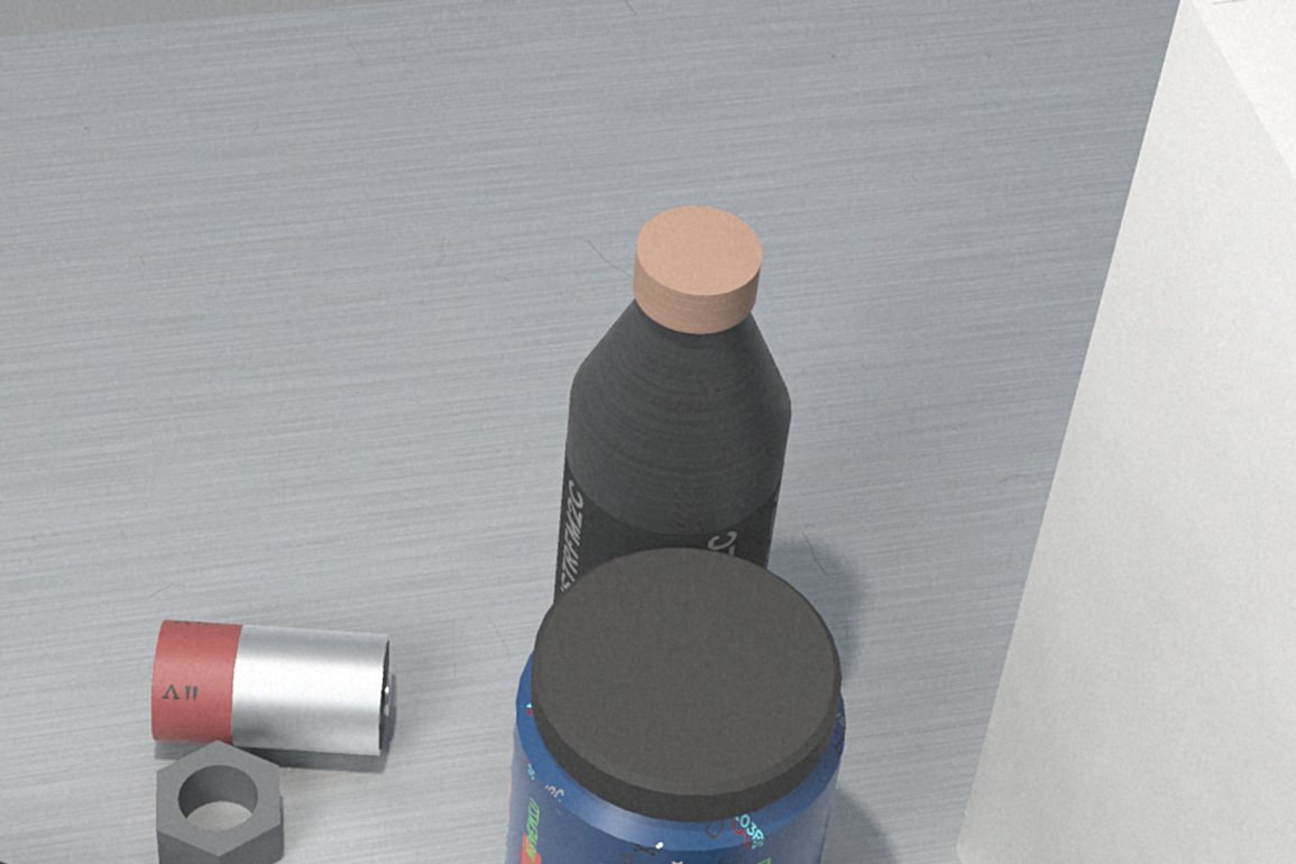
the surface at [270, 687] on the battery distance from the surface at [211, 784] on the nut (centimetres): 3.1
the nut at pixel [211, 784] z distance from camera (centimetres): 80.2
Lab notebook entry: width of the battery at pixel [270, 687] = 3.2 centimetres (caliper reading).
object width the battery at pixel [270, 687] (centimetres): 3.2
